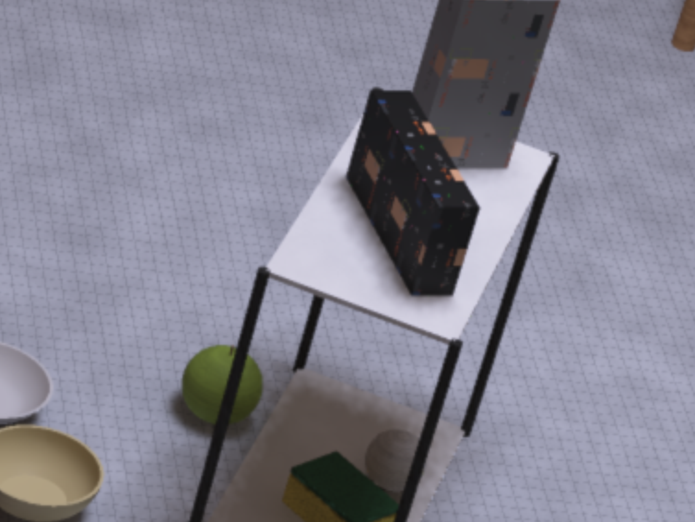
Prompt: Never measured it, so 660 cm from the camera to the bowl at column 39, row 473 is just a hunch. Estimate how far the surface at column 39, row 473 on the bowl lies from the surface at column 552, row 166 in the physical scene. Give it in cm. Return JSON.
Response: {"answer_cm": 52}

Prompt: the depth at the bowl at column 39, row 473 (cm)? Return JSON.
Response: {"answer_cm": 315}

